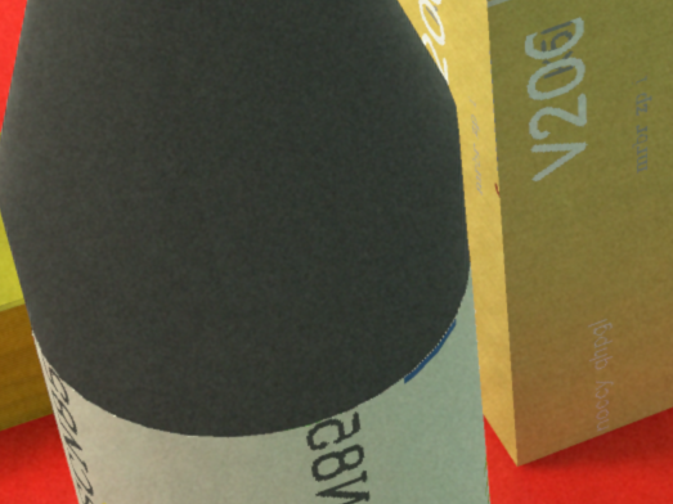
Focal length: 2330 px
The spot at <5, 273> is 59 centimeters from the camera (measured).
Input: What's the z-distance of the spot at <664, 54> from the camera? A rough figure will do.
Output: ~51 centimeters.
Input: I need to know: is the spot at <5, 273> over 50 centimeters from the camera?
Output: Yes.
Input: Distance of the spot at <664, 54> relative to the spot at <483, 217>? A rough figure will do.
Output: ~6 centimeters.
